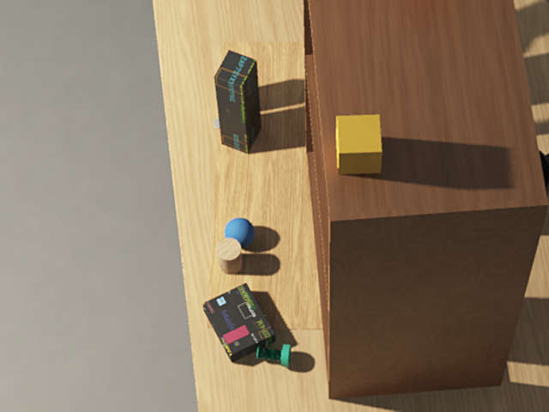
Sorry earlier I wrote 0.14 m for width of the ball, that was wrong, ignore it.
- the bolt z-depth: 2.18 m
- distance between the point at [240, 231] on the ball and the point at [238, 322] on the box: 0.13 m
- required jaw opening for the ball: 0.04 m
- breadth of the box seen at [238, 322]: 0.07 m
